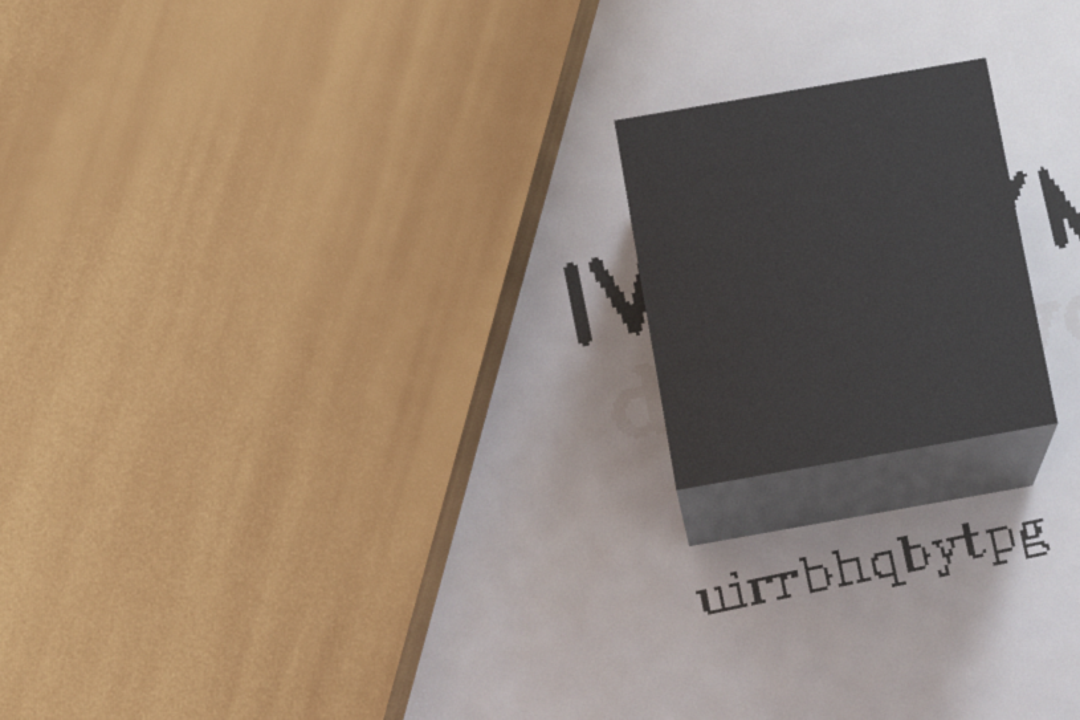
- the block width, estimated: 0.036 m
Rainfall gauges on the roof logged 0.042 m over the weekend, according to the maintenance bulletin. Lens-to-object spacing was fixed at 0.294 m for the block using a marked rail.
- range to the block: 0.294 m
